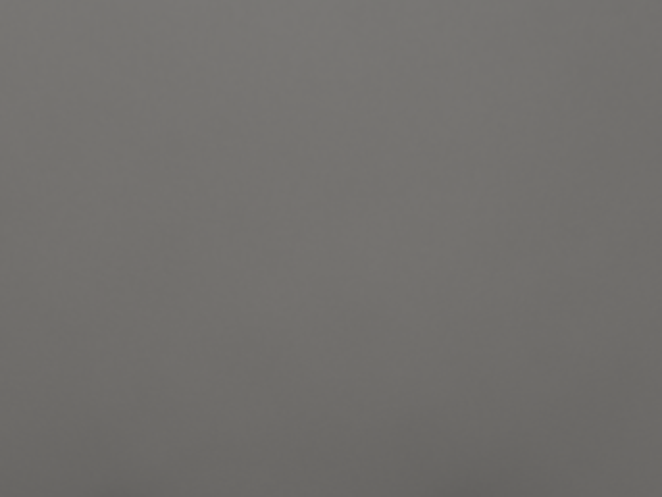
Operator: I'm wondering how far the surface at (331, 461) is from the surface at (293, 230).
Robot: 37 mm.
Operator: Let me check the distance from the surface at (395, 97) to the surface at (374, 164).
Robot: 8 mm.
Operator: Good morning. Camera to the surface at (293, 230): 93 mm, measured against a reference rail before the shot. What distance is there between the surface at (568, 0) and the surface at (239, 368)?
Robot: 62 mm.
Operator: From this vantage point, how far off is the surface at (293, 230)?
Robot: 93 mm.
